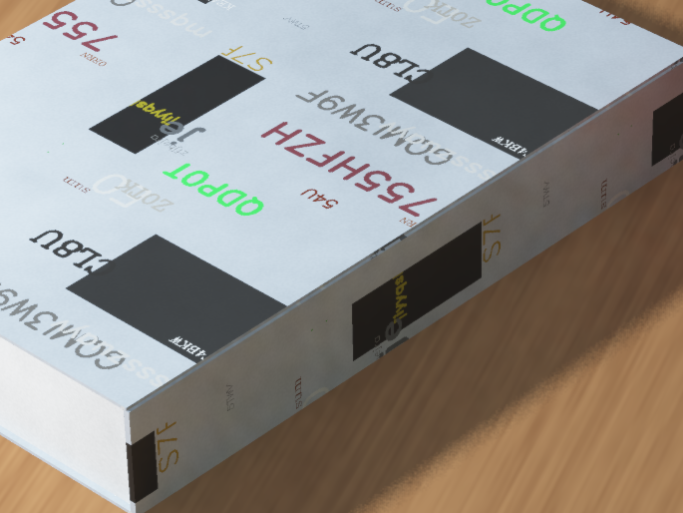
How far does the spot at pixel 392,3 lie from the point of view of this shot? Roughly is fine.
112 centimeters
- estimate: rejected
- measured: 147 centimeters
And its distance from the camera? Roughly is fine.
147 centimeters
